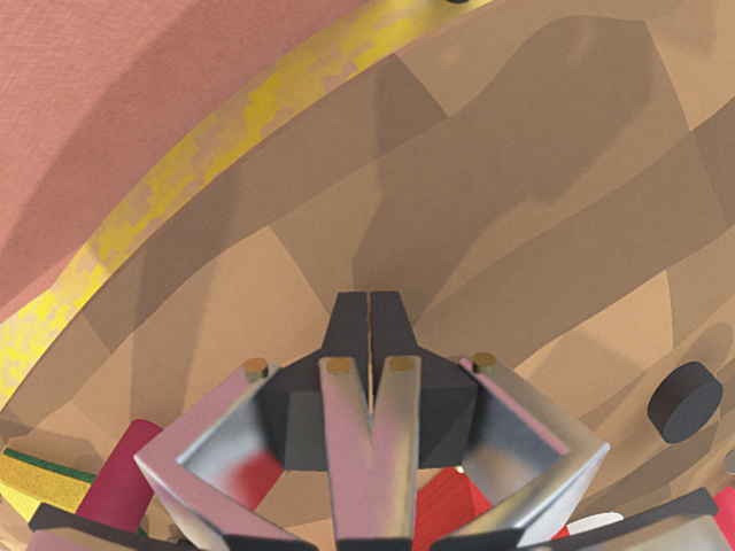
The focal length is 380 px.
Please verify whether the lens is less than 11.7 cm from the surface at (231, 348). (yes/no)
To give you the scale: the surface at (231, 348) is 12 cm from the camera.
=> No.
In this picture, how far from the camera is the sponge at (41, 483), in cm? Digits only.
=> 15
